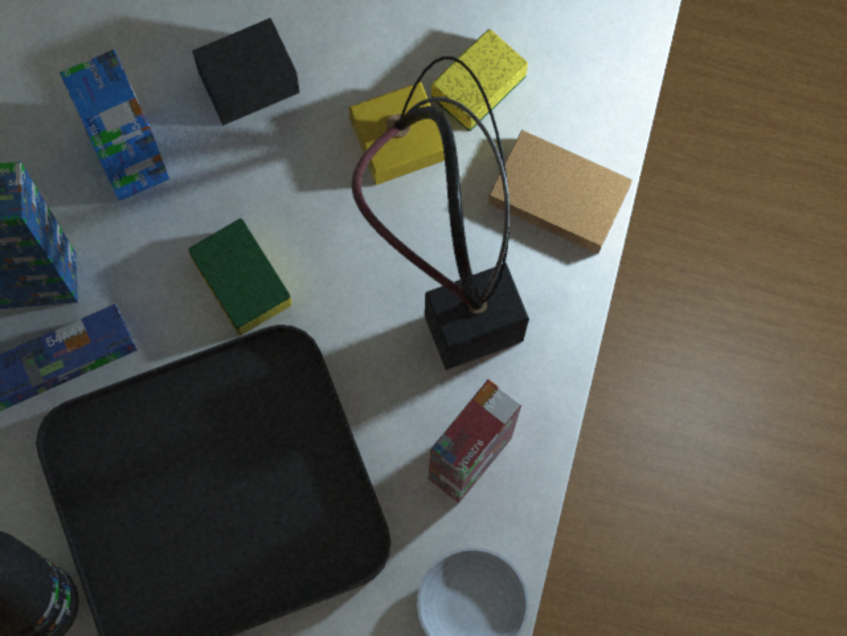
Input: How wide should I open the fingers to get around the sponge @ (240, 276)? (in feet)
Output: The physical width of the sponge @ (240, 276) comes out to 0.2 ft.
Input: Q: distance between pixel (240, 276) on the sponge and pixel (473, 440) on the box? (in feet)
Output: Measured point to point, pixel (240, 276) on the sponge and pixel (473, 440) on the box are 1.1 ft apart.
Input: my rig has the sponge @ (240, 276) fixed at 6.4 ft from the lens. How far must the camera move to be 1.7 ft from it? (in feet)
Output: Going by the figure you gave, it's 4.7 ft.
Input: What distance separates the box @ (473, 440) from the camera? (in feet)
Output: The distance from the camera to the box @ (473, 440) is 5.8 ft.
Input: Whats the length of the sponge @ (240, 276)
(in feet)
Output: The longest visible dimension of the sponge @ (240, 276) is 0.4 ft.
